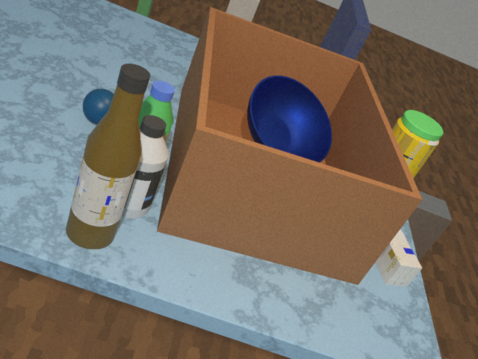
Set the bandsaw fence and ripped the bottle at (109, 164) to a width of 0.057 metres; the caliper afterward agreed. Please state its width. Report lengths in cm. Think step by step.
Real size = 5.7 cm (your figure)
No estimate is needed, so the answer is 5.7 cm.
